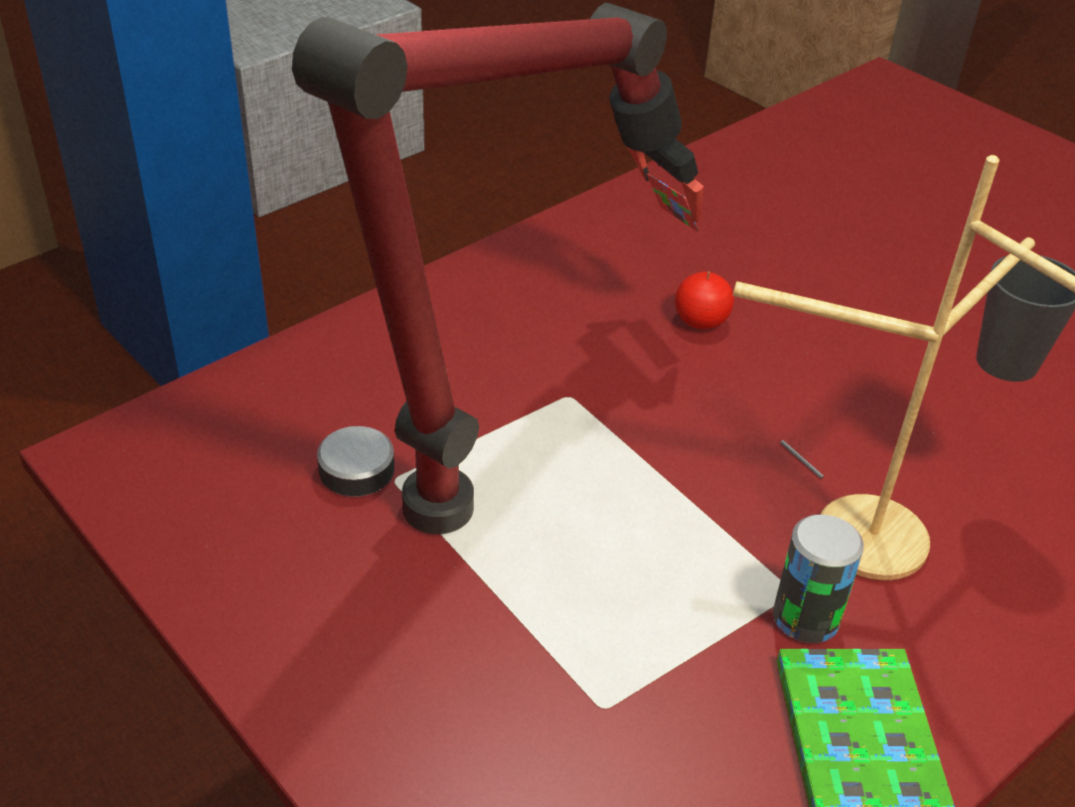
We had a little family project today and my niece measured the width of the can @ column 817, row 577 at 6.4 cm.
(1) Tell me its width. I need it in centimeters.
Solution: 6.4 cm
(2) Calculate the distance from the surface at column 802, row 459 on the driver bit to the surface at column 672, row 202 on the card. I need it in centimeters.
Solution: 34.2 cm
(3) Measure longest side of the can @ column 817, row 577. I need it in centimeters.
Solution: 13 cm
